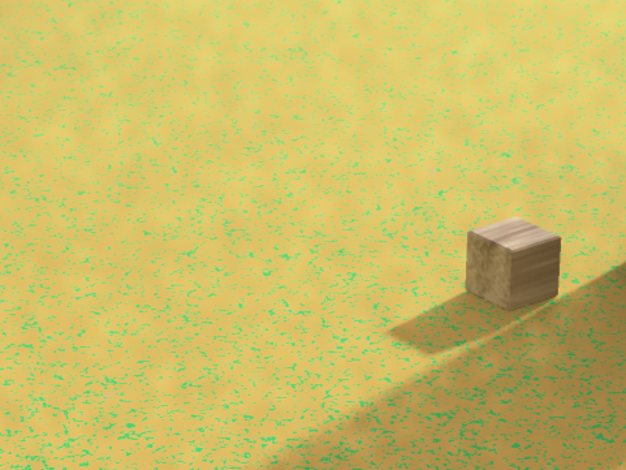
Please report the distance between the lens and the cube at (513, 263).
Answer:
55.6 centimetres.
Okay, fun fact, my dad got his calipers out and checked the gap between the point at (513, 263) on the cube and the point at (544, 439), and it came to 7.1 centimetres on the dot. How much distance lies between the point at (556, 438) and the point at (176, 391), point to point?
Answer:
9 centimetres.
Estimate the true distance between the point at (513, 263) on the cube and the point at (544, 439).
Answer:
7.1 centimetres.
